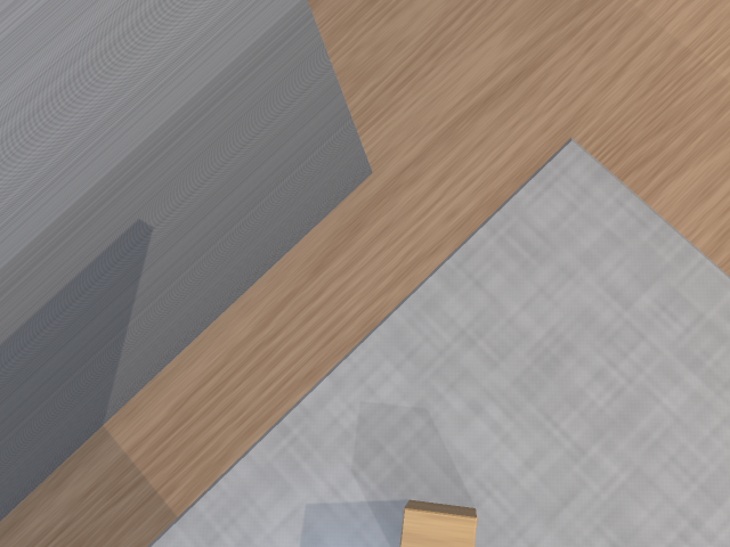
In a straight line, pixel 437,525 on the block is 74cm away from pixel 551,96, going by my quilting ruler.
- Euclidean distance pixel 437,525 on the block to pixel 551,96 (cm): 74
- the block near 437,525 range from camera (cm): 26
